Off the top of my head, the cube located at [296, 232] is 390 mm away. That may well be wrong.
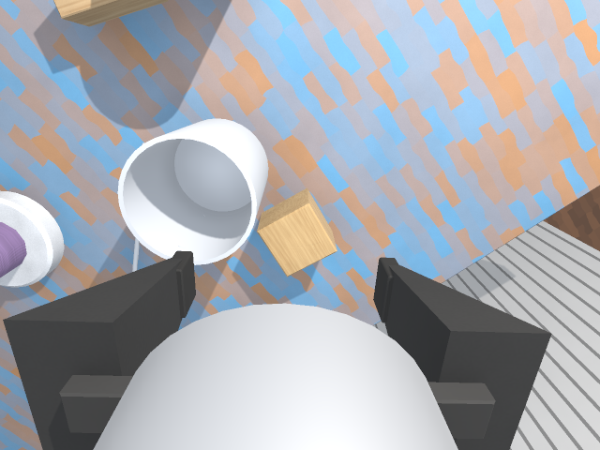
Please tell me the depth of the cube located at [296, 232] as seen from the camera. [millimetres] 292 mm
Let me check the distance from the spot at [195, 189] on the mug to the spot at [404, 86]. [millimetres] 200 mm
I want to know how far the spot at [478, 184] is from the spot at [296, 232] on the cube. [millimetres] 176 mm
